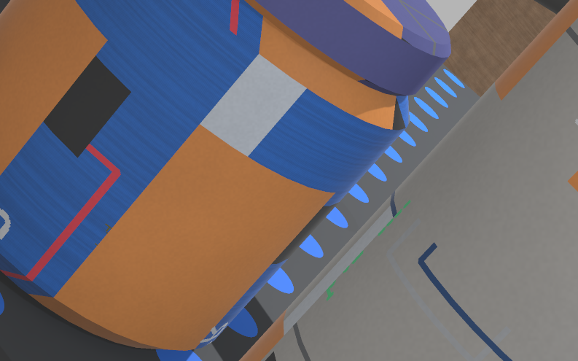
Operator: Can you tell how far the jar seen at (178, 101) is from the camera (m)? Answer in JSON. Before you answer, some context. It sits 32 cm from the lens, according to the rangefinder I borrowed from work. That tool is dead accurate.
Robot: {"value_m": 0.32}
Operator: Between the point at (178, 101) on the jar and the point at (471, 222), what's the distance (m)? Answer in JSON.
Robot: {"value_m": 0.124}
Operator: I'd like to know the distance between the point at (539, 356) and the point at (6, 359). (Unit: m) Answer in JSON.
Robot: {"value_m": 0.15}
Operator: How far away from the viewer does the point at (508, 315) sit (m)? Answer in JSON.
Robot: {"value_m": 0.205}
